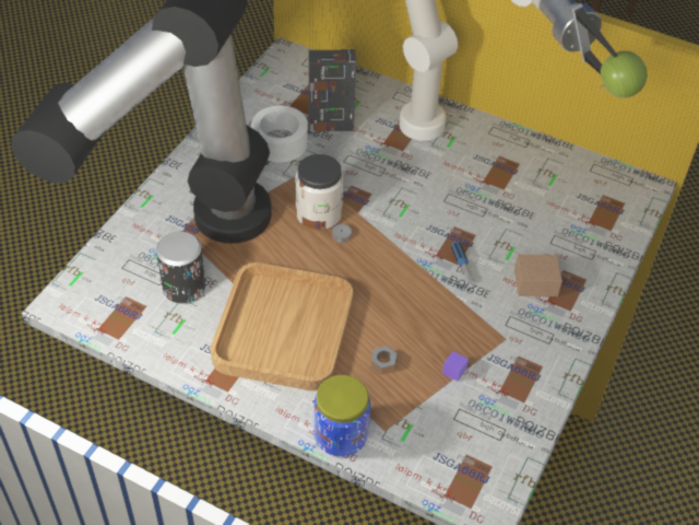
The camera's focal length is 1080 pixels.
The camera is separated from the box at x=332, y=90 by 2.05 meters.
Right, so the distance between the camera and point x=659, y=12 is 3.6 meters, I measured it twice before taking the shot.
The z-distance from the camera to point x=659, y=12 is 3.6 meters.
